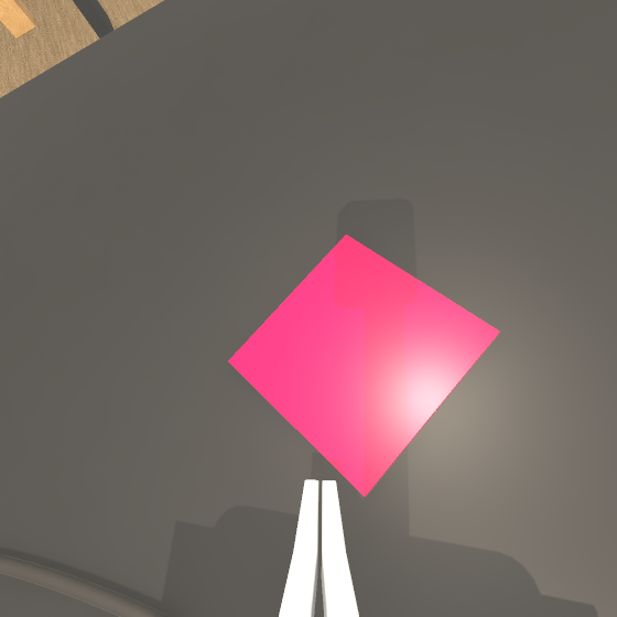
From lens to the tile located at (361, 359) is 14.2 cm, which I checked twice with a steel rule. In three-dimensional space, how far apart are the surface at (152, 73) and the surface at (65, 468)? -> 21.9 cm
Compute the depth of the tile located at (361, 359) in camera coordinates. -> 14.2 cm
